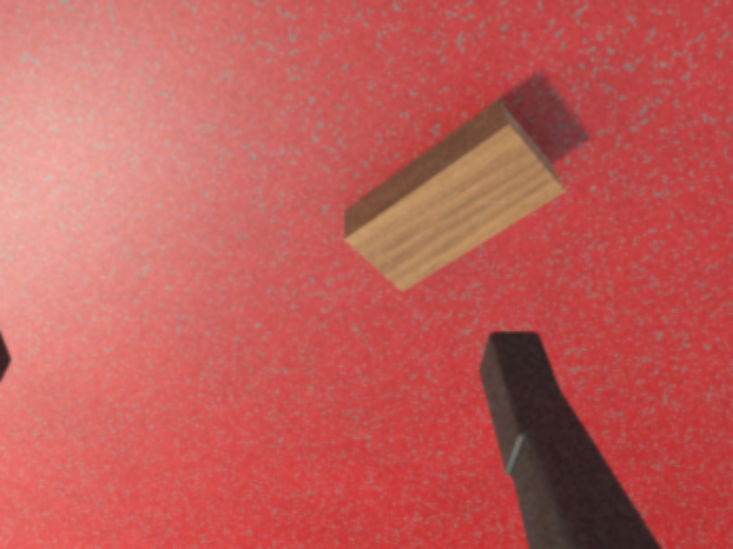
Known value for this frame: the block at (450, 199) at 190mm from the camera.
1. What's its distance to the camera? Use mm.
The depth is 190mm.
